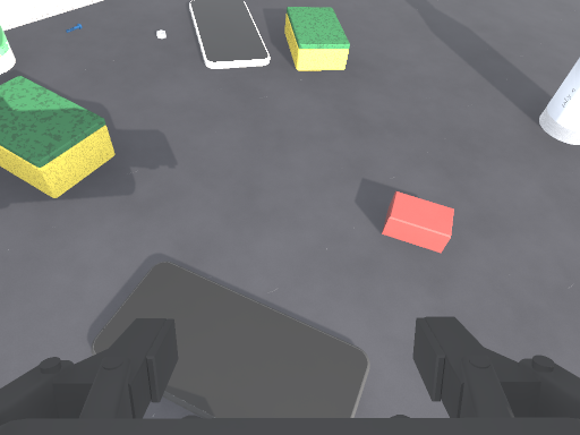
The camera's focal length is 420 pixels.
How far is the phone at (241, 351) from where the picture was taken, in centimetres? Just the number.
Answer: 24.9
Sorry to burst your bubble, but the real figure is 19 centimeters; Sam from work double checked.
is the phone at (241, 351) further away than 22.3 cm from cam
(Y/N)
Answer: N
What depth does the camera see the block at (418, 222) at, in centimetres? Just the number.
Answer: 23.6
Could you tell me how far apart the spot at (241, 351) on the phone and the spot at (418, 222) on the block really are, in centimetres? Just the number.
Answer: 12
